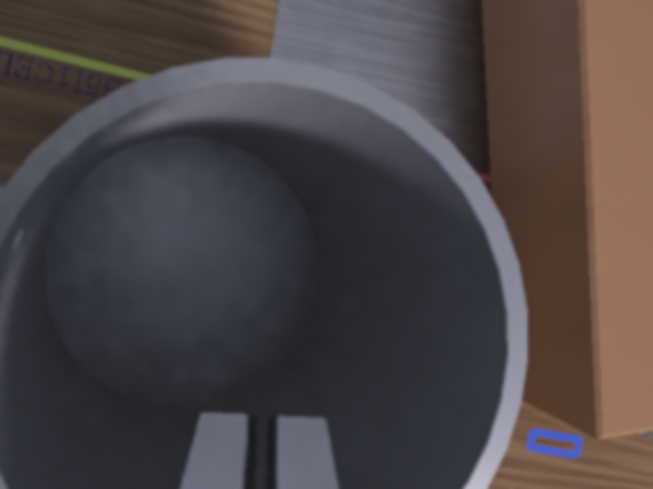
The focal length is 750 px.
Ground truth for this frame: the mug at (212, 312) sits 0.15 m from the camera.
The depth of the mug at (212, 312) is 0.15 m.
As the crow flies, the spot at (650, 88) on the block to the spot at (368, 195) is 0.06 m.
